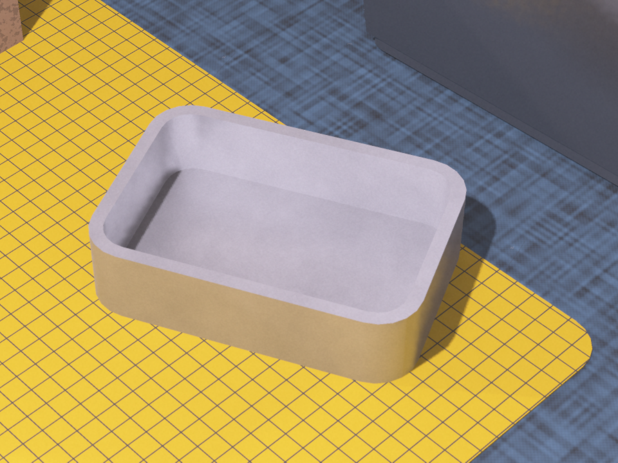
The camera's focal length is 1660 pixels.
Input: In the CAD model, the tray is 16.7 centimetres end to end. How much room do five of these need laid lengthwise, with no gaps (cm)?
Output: 83.5 centimetres
